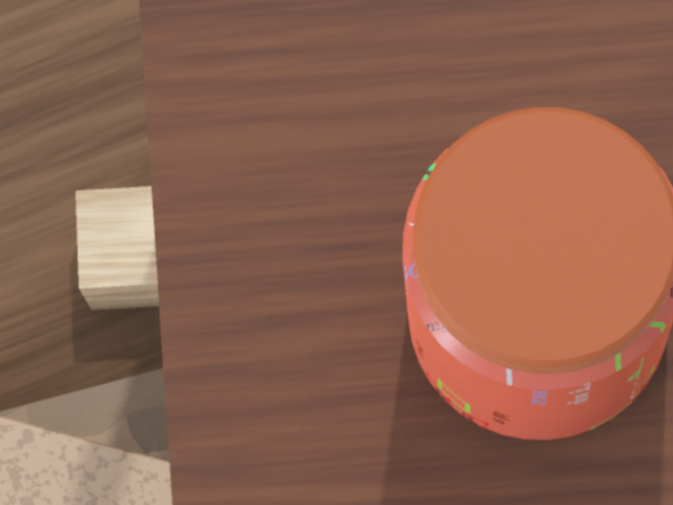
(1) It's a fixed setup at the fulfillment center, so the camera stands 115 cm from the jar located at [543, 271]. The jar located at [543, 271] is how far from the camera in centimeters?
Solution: 115 cm.
